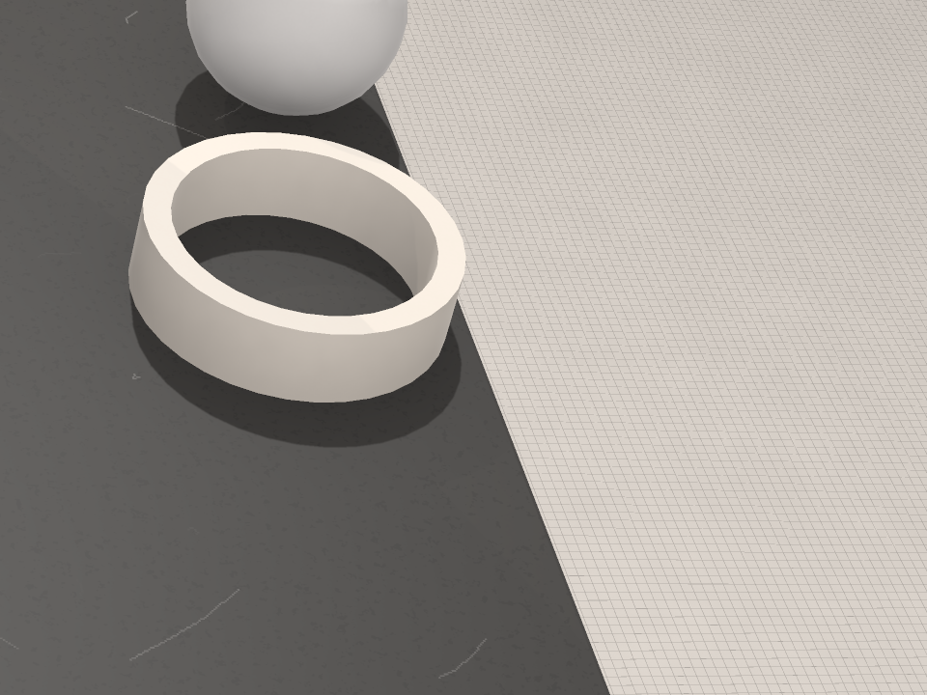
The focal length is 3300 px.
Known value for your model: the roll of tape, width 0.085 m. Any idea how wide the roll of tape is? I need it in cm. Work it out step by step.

Physical size = 8.5 cm (from the question)
Answer: 8.5 cm
